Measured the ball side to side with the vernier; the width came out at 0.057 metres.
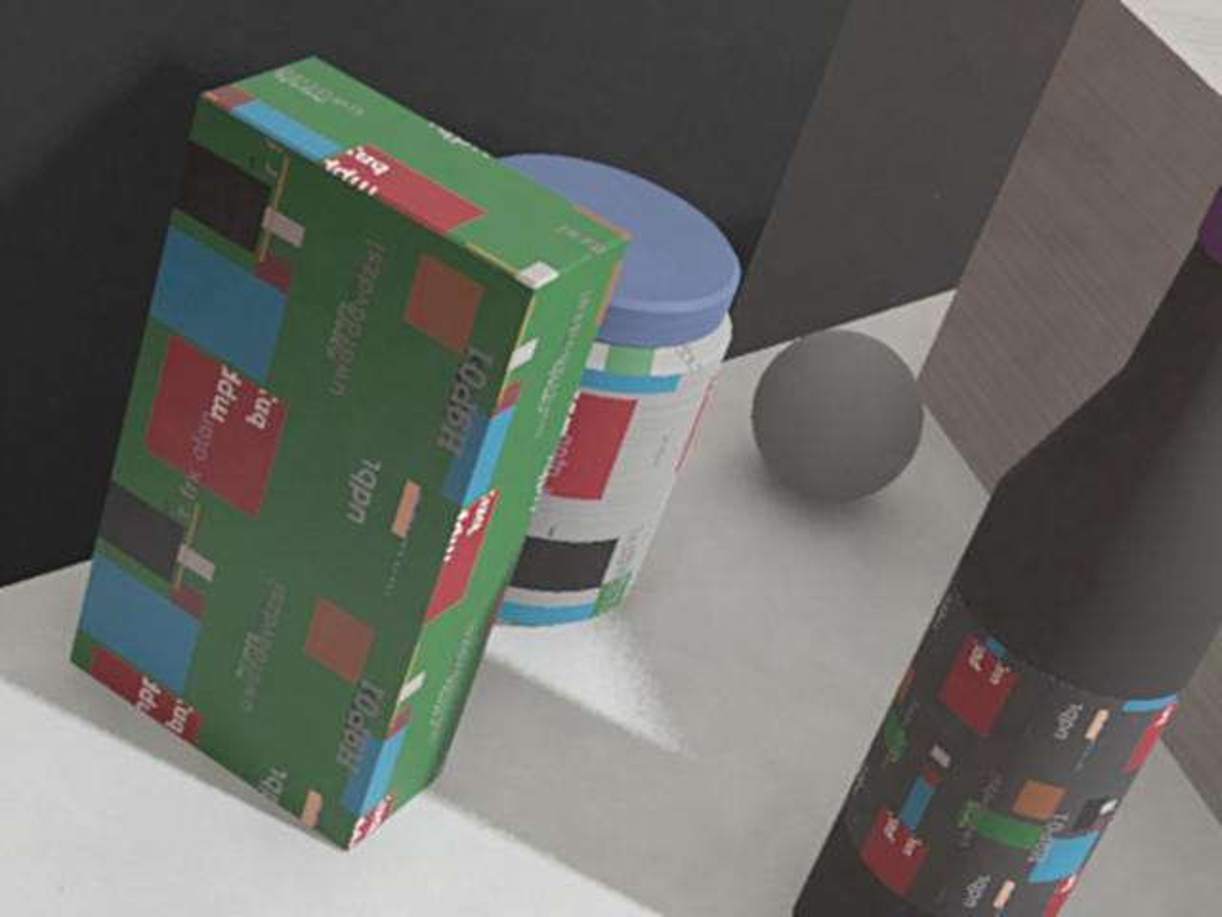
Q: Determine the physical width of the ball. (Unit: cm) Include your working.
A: Real size = 5.7 cm (given)
No estimate is needed, so the answer is 5.7 cm.
